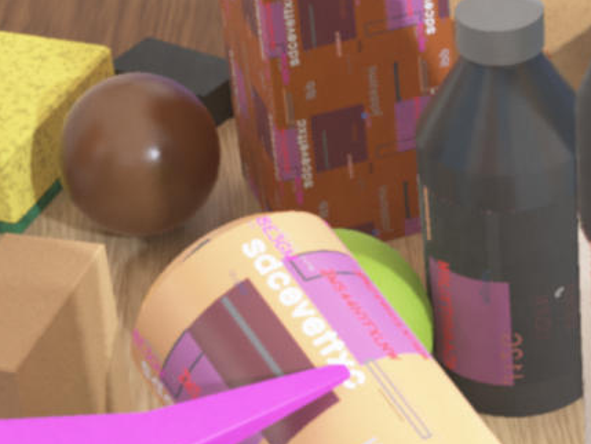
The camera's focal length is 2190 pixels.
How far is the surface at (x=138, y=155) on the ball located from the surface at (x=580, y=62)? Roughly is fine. About 20 centimeters.
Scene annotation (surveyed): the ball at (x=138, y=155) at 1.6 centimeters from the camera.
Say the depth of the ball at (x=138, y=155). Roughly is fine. It looks closer to 87 centimeters, so I'd double-check that 1.6 centimeters.
